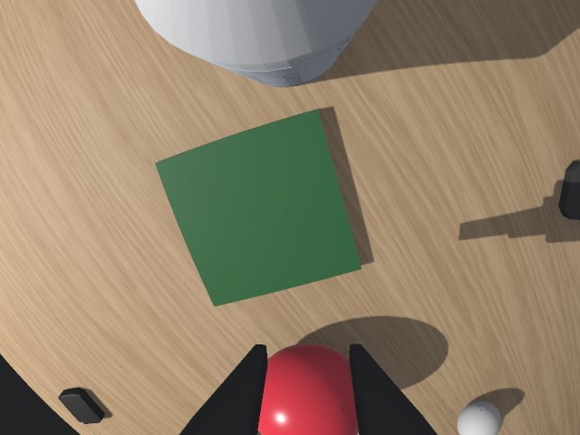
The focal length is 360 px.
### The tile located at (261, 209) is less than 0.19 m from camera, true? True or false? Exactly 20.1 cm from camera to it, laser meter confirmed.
false

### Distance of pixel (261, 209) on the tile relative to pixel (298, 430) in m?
It comes to 0.125 m.

